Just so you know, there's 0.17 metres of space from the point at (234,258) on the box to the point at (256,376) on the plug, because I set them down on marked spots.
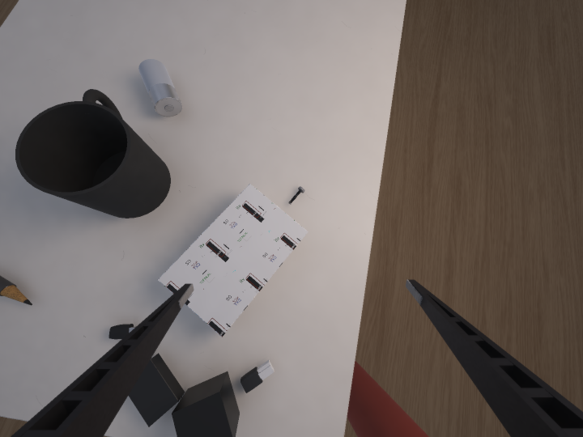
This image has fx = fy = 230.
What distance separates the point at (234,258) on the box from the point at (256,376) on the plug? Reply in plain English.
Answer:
As the crow flies, the point at (234,258) on the box to the point at (256,376) on the plug is 0.17 metres.
